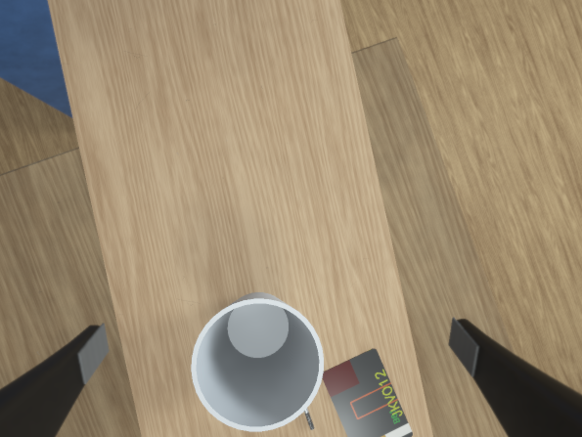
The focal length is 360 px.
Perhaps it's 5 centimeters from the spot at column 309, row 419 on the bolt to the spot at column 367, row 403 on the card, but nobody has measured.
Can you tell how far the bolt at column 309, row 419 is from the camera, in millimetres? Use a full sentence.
Measured from the camera, the bolt at column 309, row 419 is 307 mm away.
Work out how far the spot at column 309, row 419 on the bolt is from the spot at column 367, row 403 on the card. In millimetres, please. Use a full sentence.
The distance from the spot at column 309, row 419 on the bolt to the spot at column 367, row 403 on the card is 53 mm.
